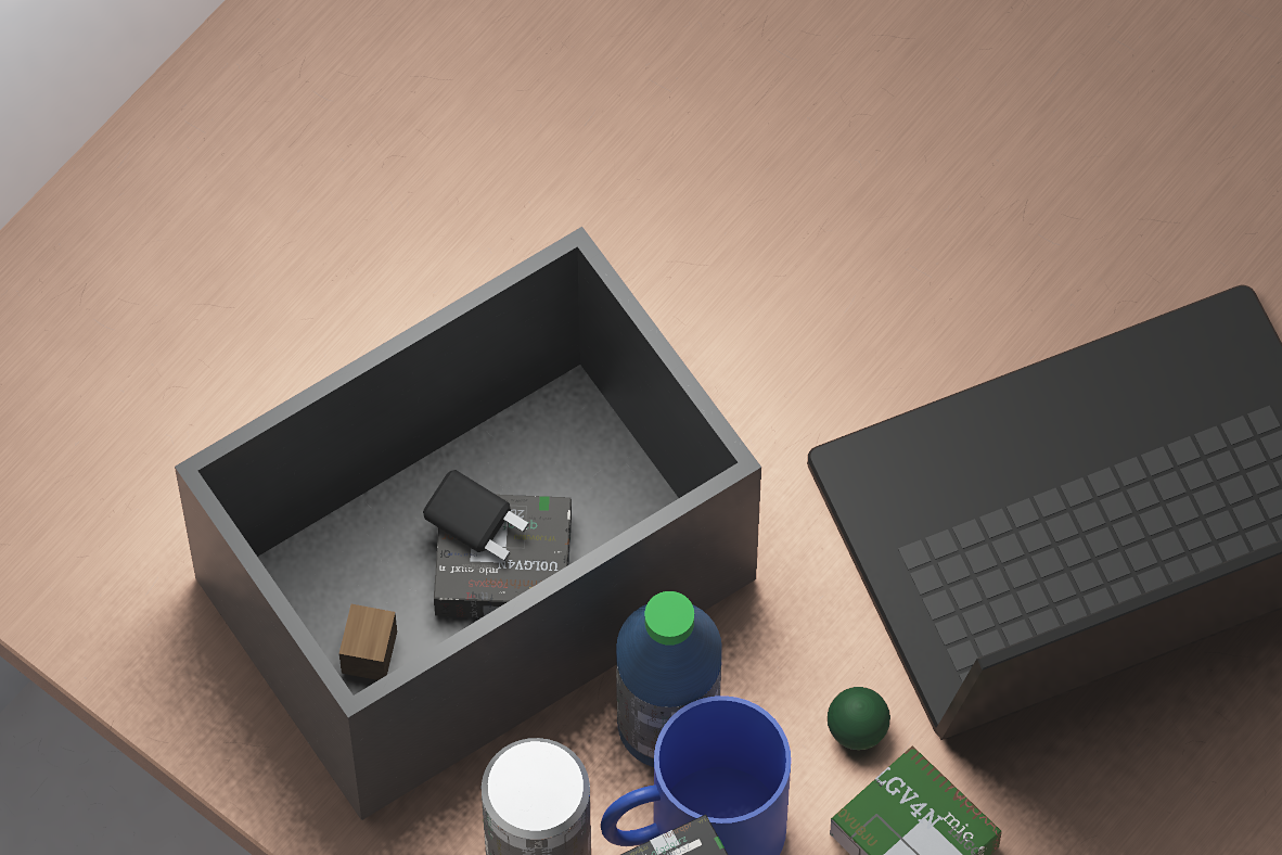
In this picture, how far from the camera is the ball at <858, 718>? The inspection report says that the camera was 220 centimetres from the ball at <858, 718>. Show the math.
Depth = 220.0 cm, as given
So the depth is 220.0 cm.
